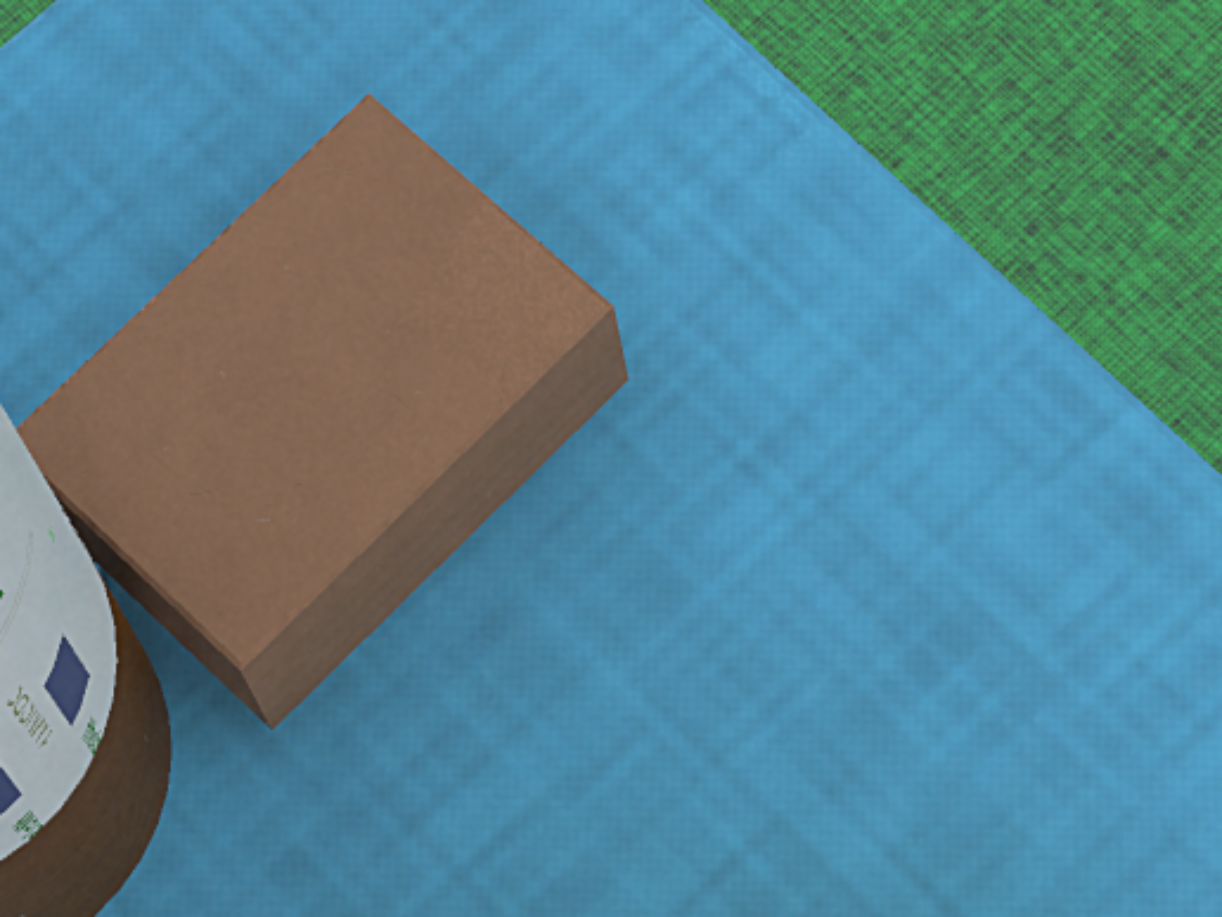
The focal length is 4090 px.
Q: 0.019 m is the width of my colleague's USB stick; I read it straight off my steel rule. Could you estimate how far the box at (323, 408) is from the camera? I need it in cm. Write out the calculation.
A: Physical span ~ 7.2 cm
Endpoints: (129, 594), (510, 219)
Apparent span = sqrt((510 - 129)**2 + (594 - 219)**2) = 535 px
Depth = focal length * physical span / apparent span = 4090 * 7.2 / 535 = 55.0 cm
